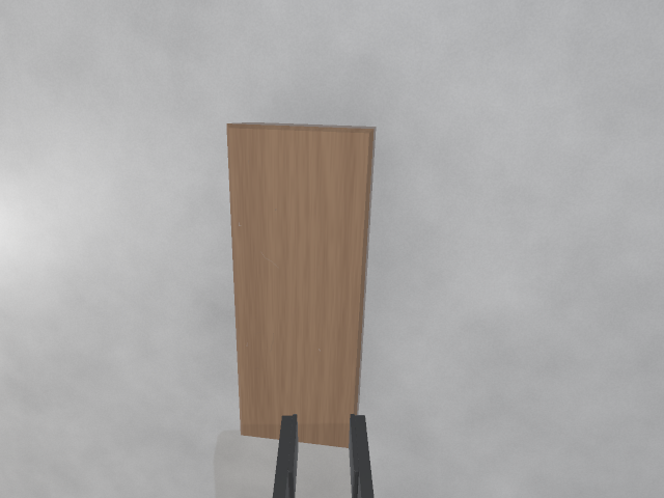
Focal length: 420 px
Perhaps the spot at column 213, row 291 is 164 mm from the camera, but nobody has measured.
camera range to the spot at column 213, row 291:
204 mm
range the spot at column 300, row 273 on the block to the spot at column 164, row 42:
111 mm
